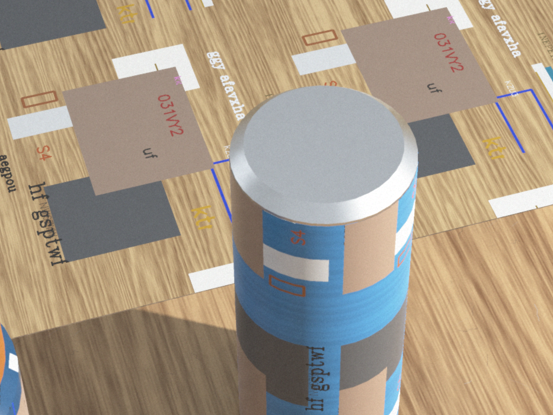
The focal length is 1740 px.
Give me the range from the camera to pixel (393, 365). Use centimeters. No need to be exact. 54 centimeters
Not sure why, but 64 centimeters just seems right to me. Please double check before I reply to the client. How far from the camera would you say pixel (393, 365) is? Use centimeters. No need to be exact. 54 centimeters
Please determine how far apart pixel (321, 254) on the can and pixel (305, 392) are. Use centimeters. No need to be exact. 7 centimeters
